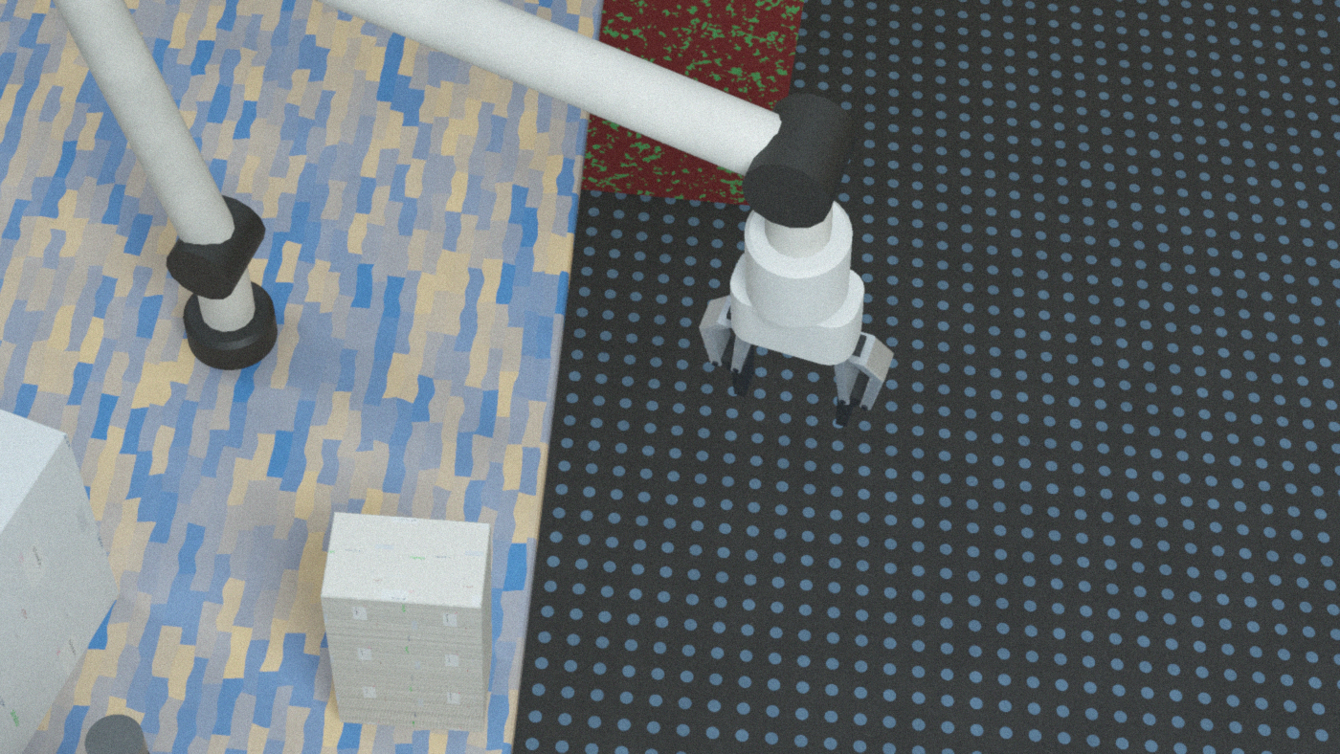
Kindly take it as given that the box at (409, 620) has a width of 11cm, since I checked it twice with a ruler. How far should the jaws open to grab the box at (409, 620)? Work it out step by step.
True size ~ 11.0 cm (given)
No estimate is needed, so the answer is 11.0 cm.
